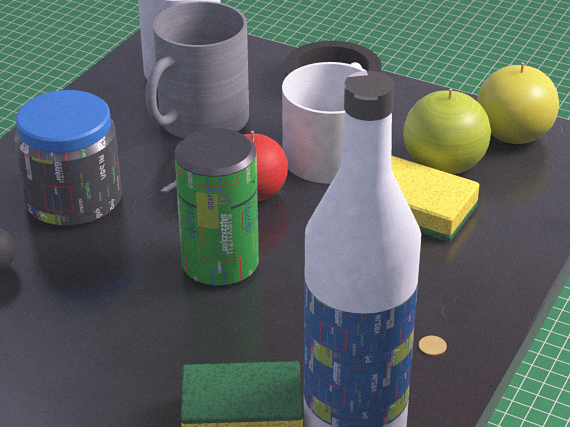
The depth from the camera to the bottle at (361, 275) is 81.7 cm.
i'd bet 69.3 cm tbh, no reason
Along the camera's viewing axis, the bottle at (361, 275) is 81.7 cm out.
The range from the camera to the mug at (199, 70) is 121.6 cm.
